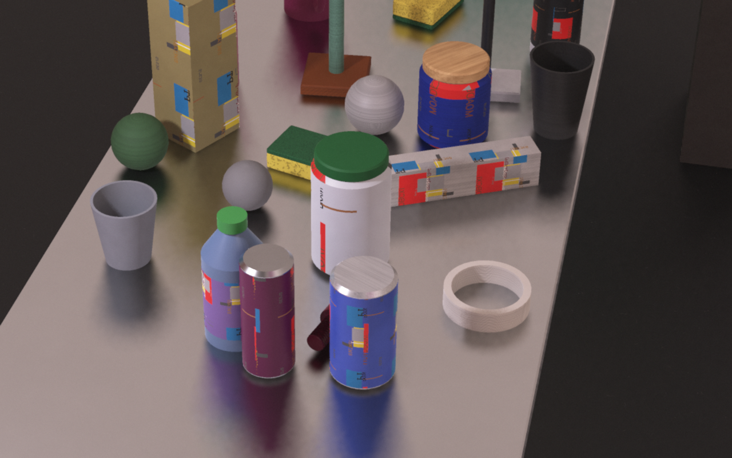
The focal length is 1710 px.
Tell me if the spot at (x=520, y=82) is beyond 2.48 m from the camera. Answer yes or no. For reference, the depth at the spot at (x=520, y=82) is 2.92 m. Yes.
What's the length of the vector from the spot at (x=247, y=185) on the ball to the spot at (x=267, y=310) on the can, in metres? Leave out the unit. 0.38
